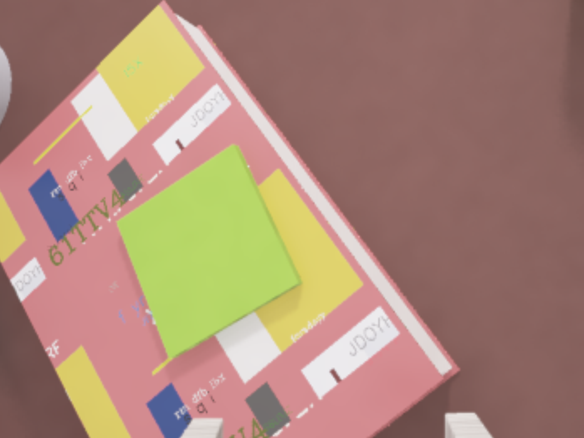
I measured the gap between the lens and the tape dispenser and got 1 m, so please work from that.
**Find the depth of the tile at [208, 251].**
0.235 m.

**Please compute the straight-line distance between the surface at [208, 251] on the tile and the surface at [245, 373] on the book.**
0.043 m.

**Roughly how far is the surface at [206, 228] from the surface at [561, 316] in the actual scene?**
0.122 m.

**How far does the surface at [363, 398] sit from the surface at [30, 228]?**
0.151 m.

